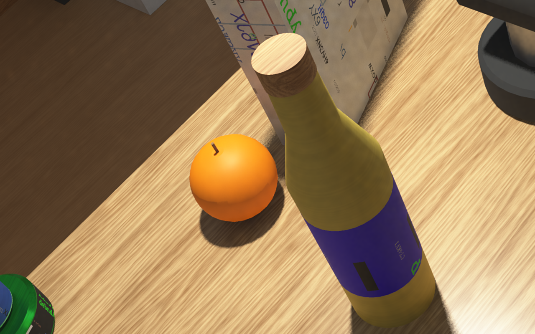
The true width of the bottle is 58 millimetres.
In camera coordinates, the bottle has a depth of 482 millimetres.
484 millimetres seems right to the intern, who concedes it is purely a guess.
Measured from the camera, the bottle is 482 millimetres away.
